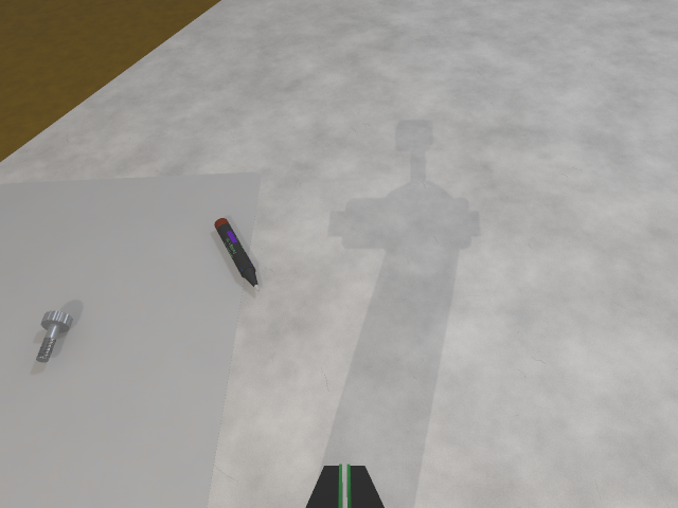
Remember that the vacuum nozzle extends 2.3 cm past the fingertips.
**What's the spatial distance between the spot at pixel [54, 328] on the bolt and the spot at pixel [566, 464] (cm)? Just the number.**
44.4

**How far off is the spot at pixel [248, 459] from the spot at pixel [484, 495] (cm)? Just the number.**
17.6

